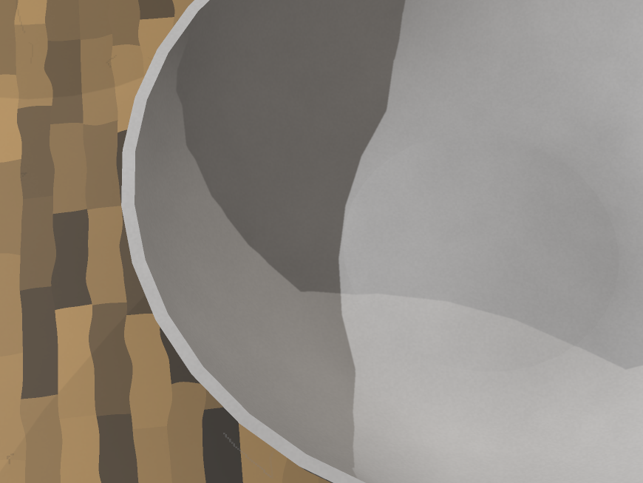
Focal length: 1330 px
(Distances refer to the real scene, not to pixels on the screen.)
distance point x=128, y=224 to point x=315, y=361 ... 5.7 cm
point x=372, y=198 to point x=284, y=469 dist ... 7.7 cm
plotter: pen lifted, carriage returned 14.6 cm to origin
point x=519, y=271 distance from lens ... 33.9 cm
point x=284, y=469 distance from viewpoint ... 31.5 cm
